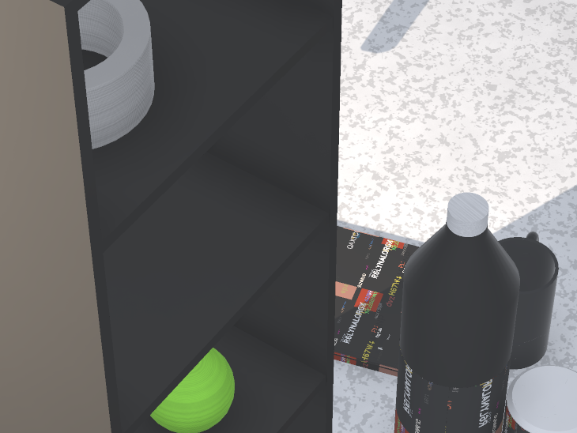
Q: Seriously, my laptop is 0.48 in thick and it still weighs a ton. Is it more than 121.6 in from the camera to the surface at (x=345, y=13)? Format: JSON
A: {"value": false}
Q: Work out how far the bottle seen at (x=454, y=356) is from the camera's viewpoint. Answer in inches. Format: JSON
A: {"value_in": 59.3}
